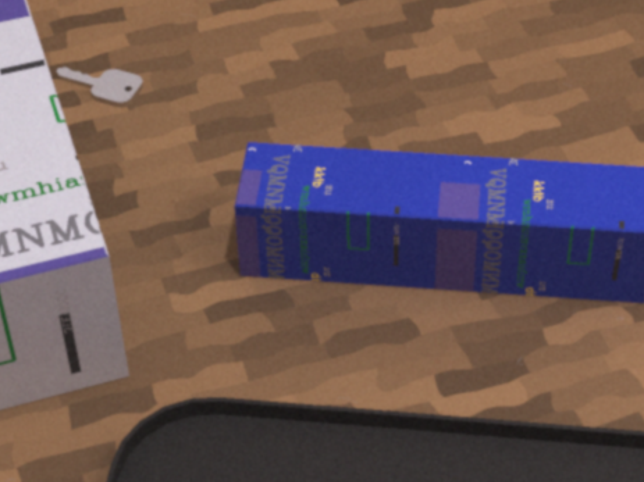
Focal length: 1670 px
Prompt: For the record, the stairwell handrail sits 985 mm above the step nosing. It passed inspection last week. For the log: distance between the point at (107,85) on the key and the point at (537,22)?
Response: 221 mm

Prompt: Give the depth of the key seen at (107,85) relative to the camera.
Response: 821 mm

